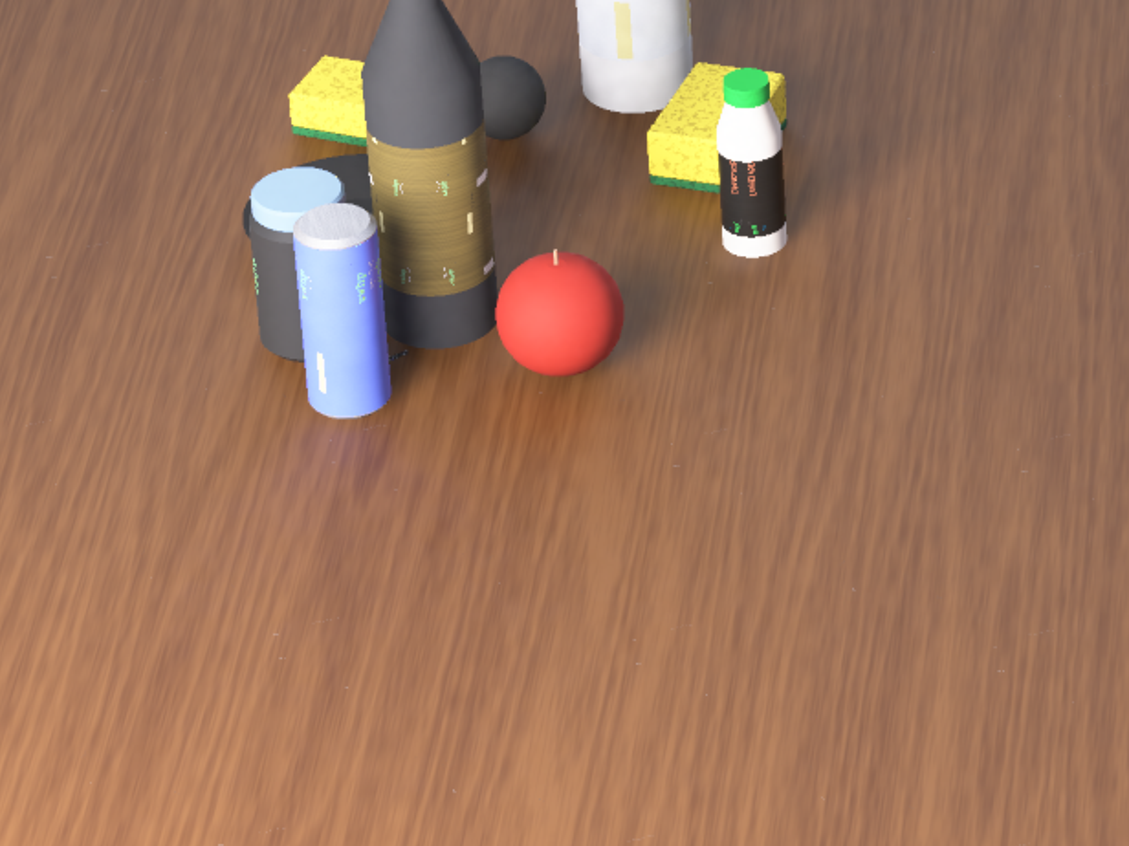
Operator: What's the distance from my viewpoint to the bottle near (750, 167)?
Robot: 4.84 m.
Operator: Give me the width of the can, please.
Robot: 0.05 m.
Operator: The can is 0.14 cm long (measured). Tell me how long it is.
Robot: I think there's been a mix-up: it looks like 0.14 m, not 0.14 cm.
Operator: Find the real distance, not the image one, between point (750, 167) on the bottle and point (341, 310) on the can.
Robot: 0.31 m.
